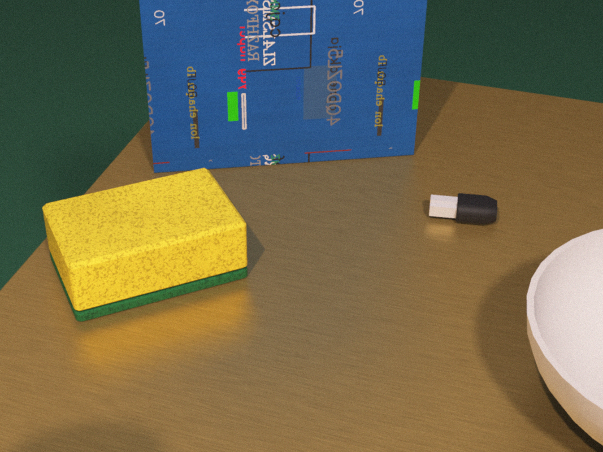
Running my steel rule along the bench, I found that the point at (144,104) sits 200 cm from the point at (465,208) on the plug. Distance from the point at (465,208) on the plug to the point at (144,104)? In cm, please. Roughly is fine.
200
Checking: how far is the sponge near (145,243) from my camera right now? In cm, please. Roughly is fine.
65
